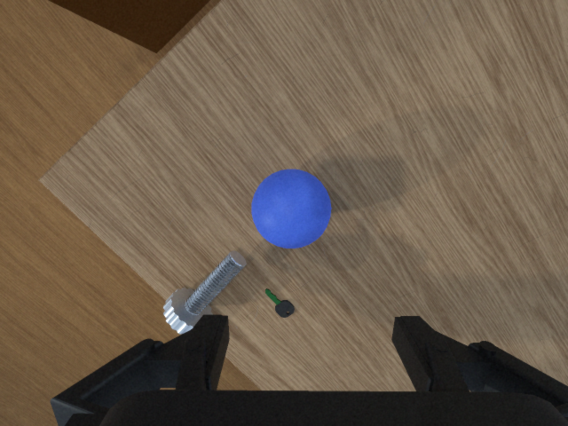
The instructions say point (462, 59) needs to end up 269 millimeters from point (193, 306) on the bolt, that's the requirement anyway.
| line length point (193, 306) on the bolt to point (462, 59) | 320 millimeters |
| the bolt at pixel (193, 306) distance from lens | 273 millimeters |
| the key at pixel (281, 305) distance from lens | 307 millimeters |
